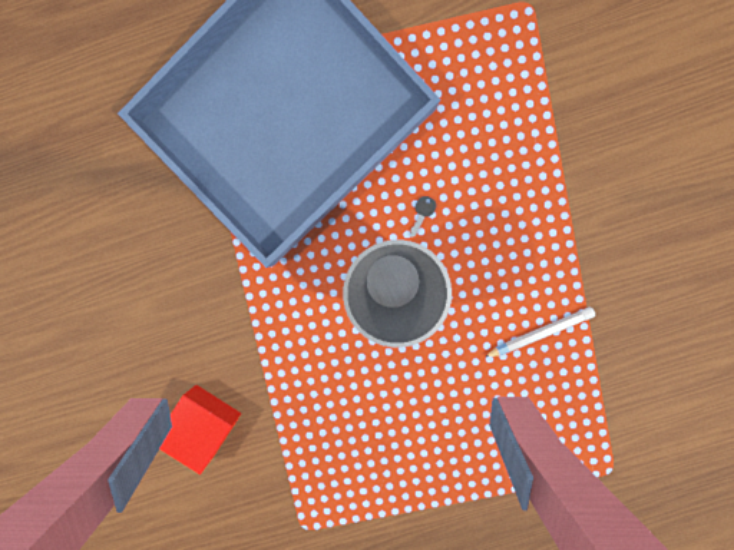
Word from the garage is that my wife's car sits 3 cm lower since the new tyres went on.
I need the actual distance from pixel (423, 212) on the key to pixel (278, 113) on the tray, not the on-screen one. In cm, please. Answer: about 15.7 centimeters
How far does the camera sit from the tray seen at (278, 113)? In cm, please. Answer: about 39.5 centimeters
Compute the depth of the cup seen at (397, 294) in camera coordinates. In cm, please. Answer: about 40.5 centimeters
